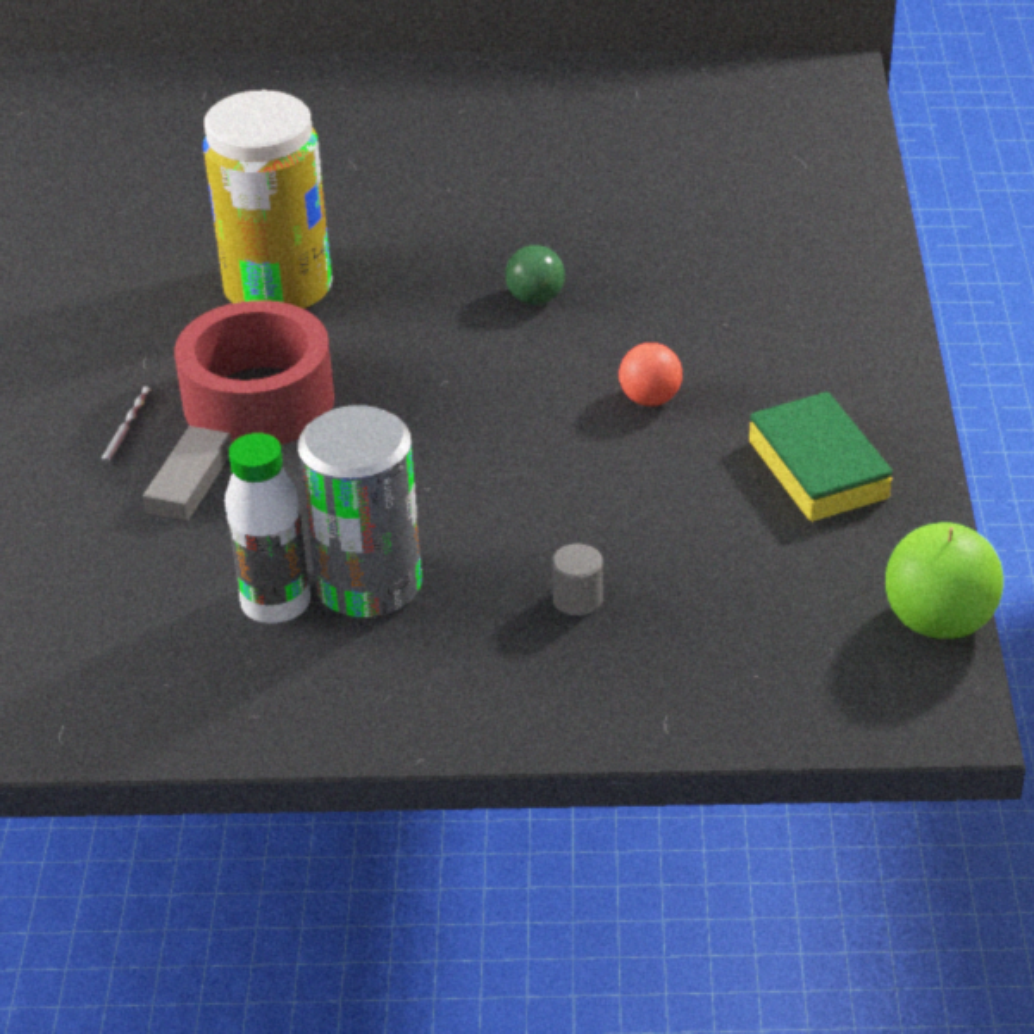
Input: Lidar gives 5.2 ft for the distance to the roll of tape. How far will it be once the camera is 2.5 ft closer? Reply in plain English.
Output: Going by the figure you gave, it's 2.7 ft.
